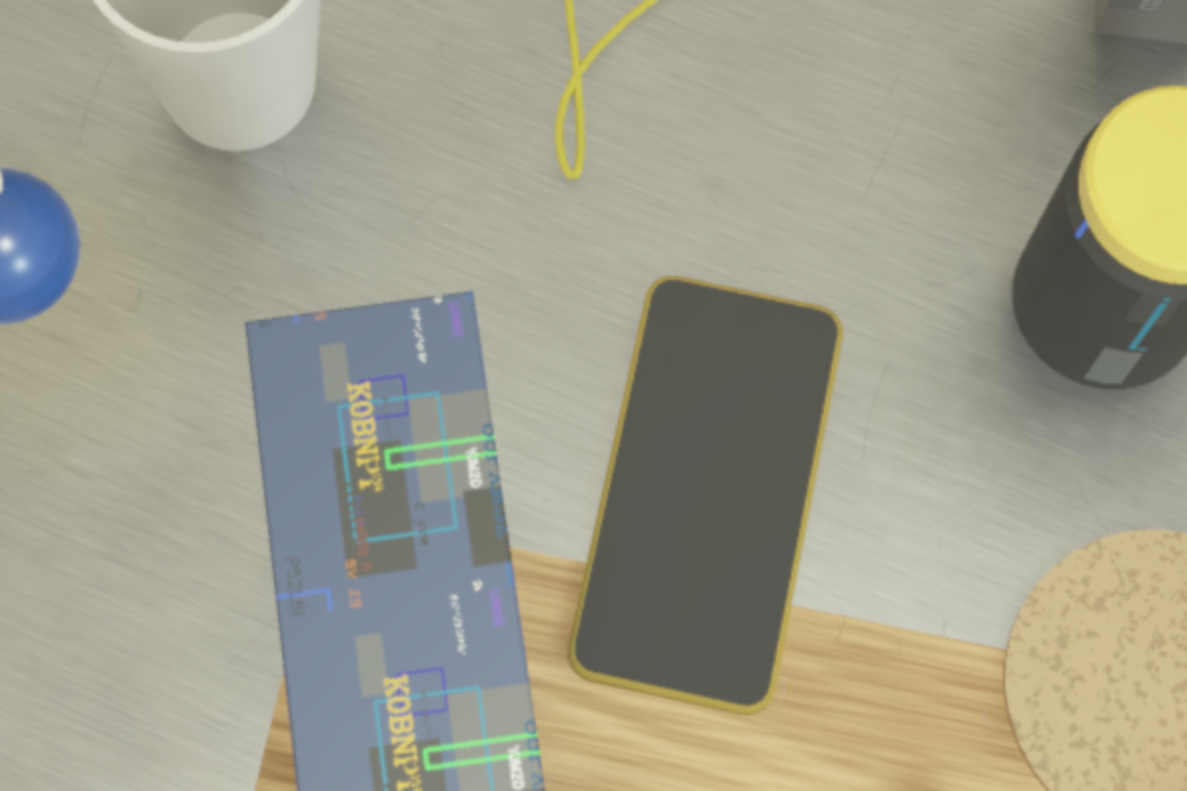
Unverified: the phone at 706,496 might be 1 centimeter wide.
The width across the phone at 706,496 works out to 6.8 centimeters.
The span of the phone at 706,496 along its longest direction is 14.1 centimeters.
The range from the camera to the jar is 76.2 centimeters.
